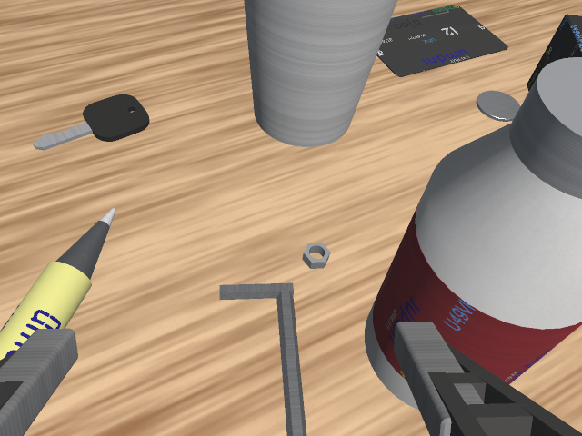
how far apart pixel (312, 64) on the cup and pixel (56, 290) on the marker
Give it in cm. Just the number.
12.8

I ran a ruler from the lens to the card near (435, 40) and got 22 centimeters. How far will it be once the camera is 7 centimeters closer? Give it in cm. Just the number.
15

